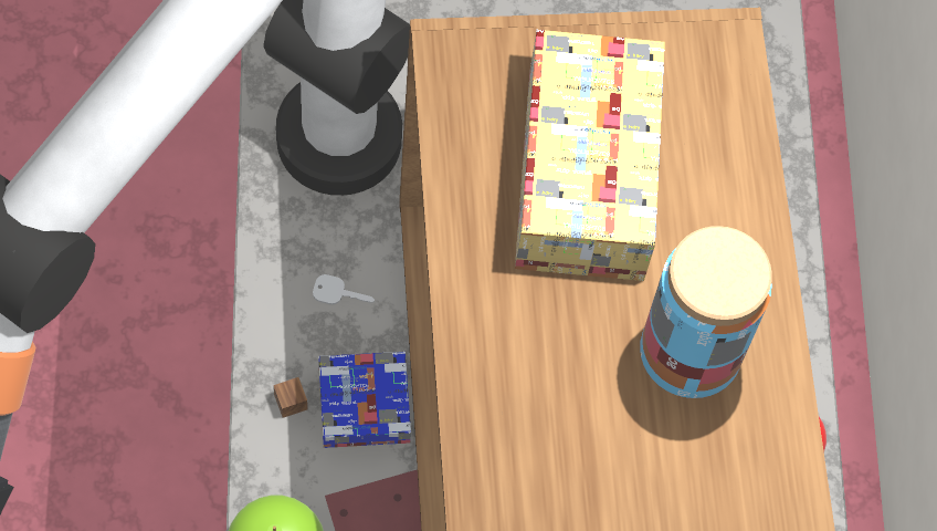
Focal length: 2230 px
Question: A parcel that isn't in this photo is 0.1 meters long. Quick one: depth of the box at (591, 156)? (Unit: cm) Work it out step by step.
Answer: True size ~ 9.9 cm
Endpoints: (523, 150), (659, 160)
Size in pixels = sqrt((659 - 523)**2 + (160 - 150)**2) = 136 px
Depth = focal length * true size / size in pixels = 2230 * 9.9 / 136 = 162.3 cm
